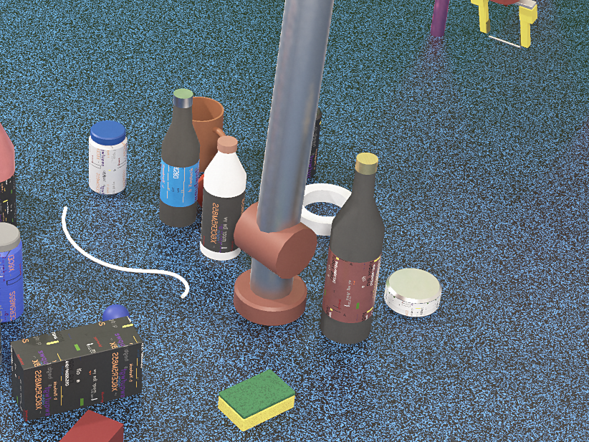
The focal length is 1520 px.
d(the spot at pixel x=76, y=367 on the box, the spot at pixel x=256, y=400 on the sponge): 25 cm
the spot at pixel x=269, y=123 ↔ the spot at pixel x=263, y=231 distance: 17 cm
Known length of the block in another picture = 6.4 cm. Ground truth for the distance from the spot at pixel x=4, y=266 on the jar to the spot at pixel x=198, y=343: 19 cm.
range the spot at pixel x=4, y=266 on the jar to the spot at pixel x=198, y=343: 19 cm
